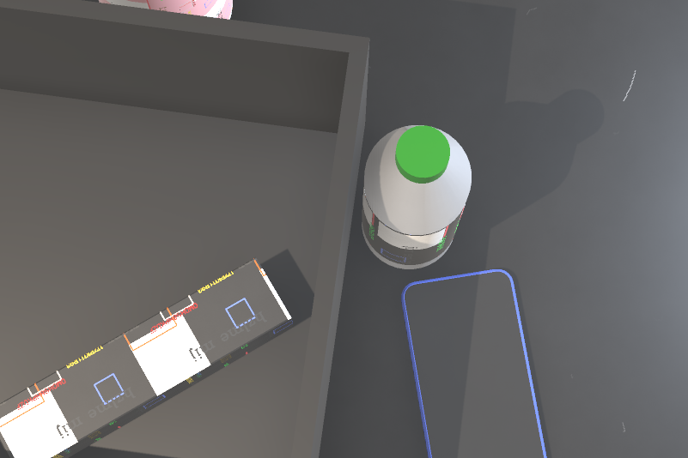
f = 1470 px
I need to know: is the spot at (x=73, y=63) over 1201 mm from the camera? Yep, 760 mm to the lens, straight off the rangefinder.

Nope.

